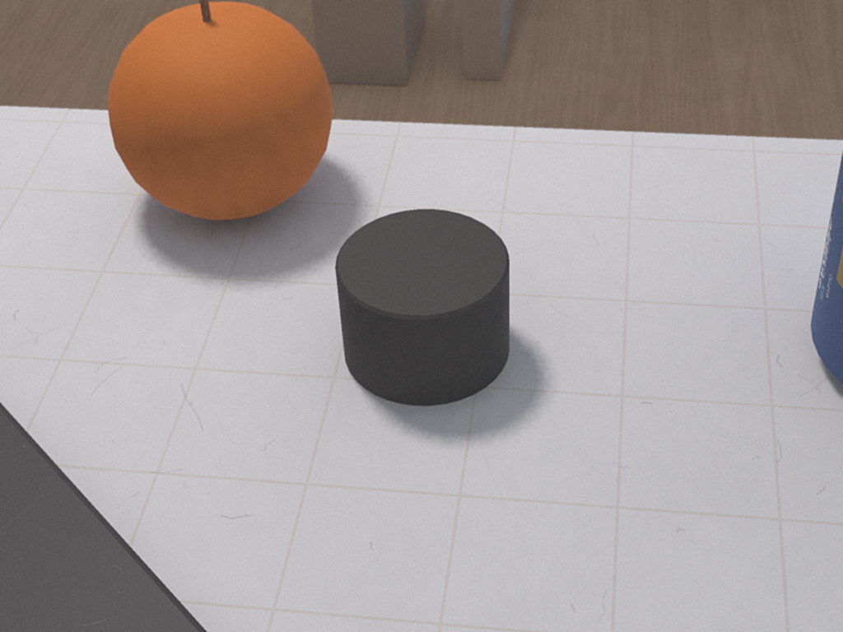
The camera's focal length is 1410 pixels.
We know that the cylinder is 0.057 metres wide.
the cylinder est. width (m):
0.057
